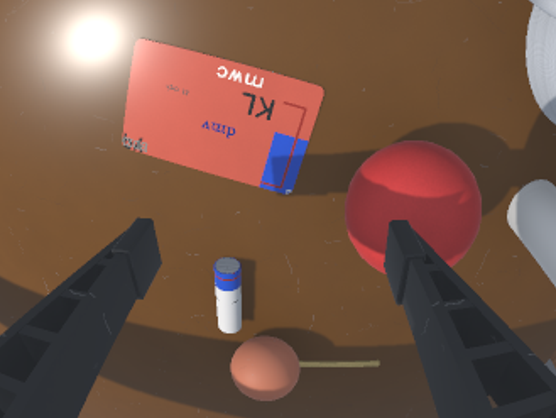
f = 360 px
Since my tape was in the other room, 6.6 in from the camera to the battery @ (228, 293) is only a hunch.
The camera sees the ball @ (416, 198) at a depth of 4.5 in.
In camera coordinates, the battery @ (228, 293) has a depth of 7.6 in.
